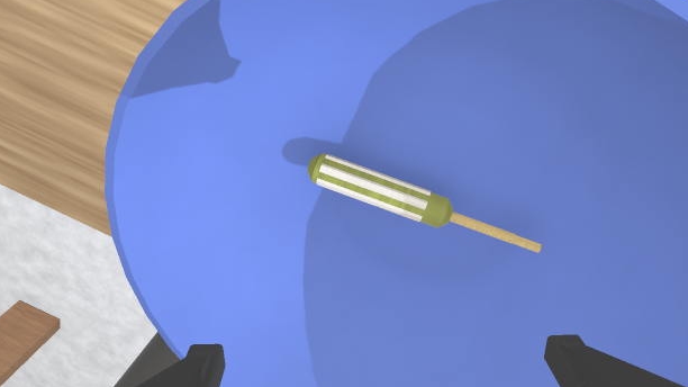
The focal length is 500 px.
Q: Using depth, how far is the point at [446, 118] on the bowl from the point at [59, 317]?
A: Estimated: 1908 mm.
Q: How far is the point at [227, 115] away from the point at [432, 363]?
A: Around 133 mm, point to point.
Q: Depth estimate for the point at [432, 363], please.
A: Close to 212 mm.
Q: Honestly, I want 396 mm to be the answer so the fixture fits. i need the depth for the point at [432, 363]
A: That's 212 mm.
